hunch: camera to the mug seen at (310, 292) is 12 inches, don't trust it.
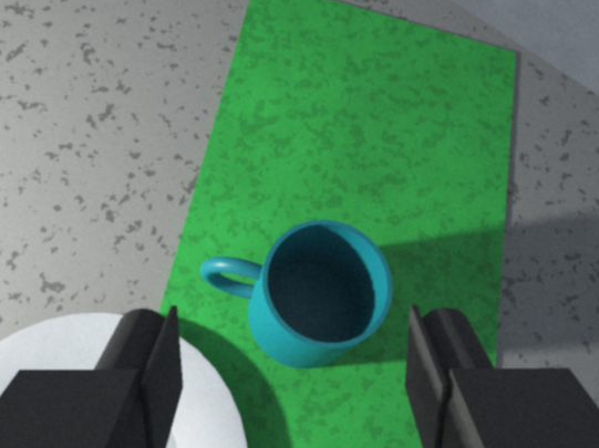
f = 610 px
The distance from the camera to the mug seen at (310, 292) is 17.2 inches.
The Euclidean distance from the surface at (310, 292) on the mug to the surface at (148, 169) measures 6 inches.
